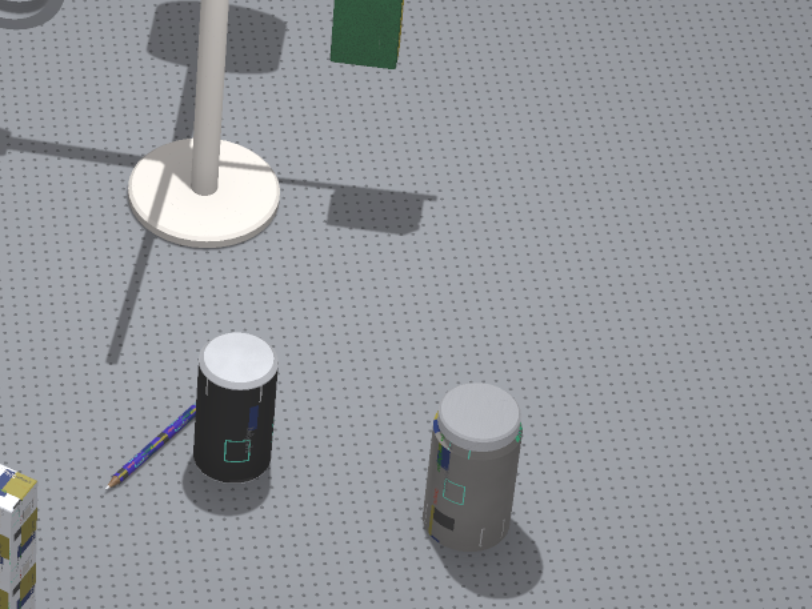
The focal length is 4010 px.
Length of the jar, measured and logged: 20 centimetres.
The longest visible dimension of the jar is 20 centimetres.
